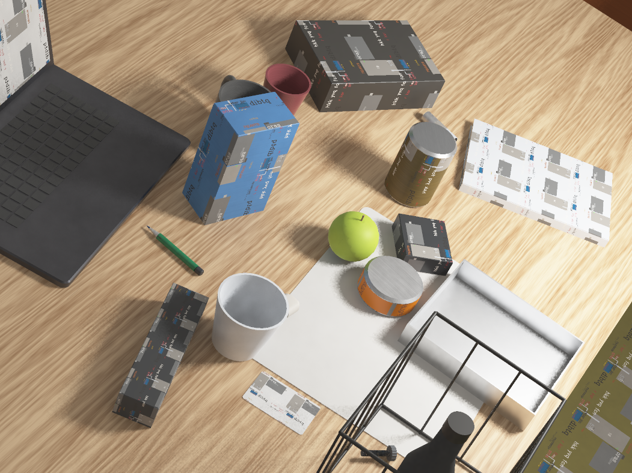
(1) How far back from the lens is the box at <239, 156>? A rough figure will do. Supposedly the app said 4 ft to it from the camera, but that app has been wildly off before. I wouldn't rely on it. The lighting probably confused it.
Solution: Roughly 6 ft.
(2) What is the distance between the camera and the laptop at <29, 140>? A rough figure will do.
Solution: Roughly 6 ft.
